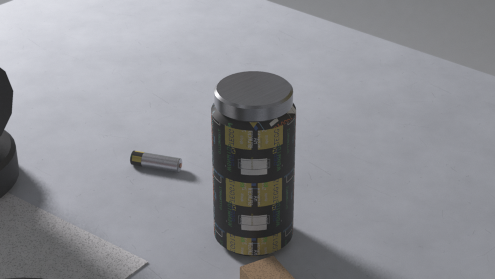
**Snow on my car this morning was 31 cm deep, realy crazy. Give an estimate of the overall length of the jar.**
around 15.7 cm

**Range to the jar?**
around 80.8 cm

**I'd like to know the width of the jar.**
around 6.8 cm

